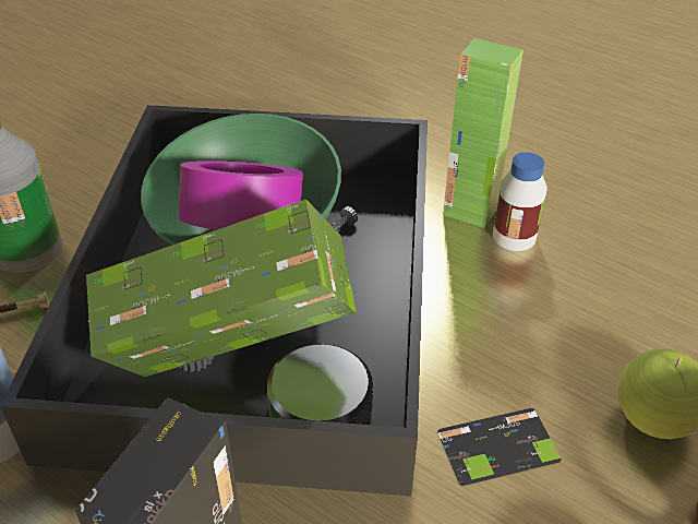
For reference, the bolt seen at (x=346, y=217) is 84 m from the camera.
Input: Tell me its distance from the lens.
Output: Roughly 84.3 centimeters. The 84 m figure must have the wrong number or unit.
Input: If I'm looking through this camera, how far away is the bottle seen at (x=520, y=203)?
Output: 79 centimeters
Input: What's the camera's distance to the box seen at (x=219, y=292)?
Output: 61.9 centimeters
